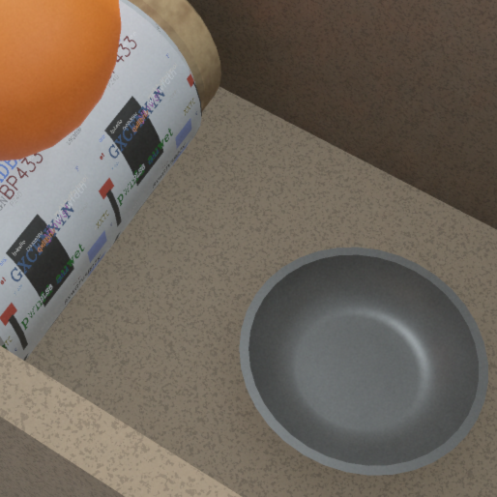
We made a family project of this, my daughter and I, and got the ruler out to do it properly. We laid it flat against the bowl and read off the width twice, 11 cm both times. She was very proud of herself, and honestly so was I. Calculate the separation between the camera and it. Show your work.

Physical span = 11.0 cm (as stated)
Edge pixels: (251, 304), (476, 417)
Span in pixels = sqrt((476 - 251)^2 + (417 - 304)^2) = 252 px
Focal length ≈ 1210 px
Depth = focal length * physical span / span in pixels = 1210 * 11.0 / 252 = 52.8 cm
